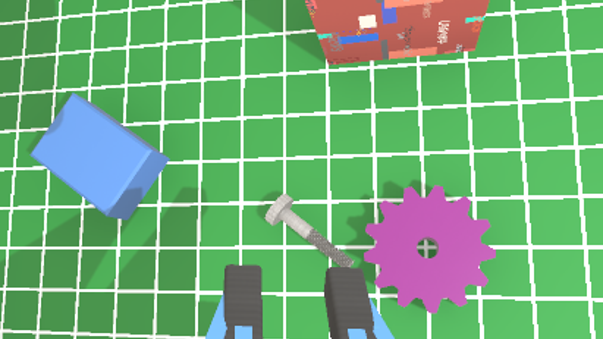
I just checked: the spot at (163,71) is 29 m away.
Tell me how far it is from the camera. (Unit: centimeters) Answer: 29 m can't be right. It looks like about 29.1 cm.
